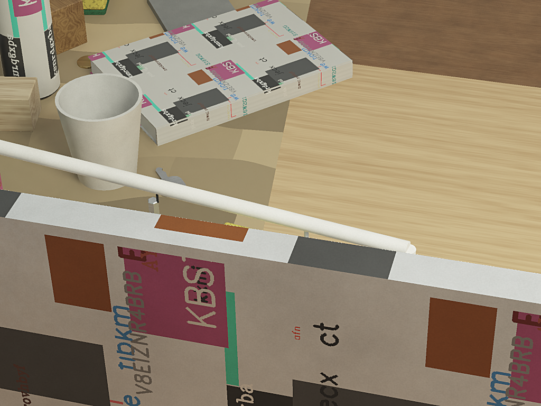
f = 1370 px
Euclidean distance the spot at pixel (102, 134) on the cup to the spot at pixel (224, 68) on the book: 20.5 centimetres
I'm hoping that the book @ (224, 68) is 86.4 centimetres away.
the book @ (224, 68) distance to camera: 132.5 centimetres
